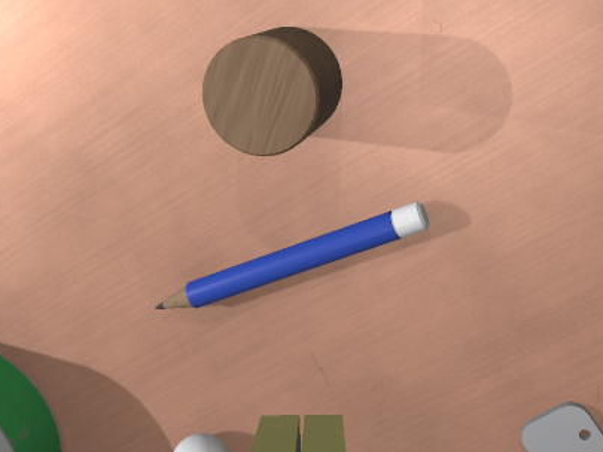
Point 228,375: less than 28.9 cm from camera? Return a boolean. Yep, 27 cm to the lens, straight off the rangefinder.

True

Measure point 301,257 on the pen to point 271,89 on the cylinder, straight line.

5.5 cm

